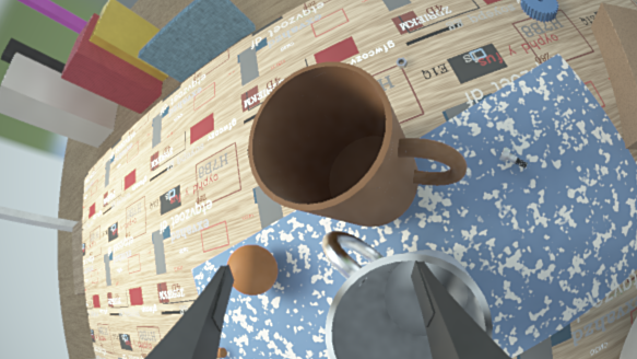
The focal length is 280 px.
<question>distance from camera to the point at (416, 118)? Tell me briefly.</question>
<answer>23.6 cm, roughly.</answer>
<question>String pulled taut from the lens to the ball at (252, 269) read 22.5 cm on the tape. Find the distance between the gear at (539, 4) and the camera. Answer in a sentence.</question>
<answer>The depth is 18.6 cm.</answer>
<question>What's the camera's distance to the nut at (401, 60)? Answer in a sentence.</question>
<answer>That's 25.2 cm.</answer>
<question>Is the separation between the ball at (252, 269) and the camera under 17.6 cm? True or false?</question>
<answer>False.</answer>
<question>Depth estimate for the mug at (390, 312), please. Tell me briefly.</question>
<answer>20.5 cm.</answer>
